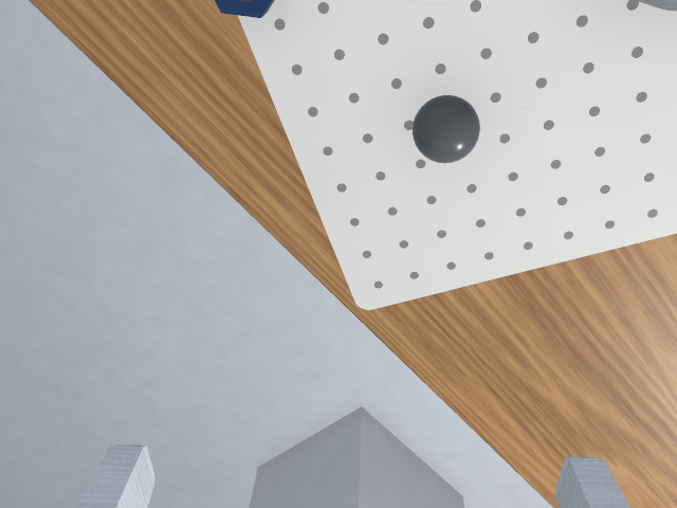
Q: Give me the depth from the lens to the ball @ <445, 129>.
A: 32.6 cm
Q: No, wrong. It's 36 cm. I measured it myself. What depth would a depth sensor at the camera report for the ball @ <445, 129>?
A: 36 cm
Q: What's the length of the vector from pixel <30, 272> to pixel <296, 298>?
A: 76.1 cm
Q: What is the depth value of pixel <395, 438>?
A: 187.4 cm
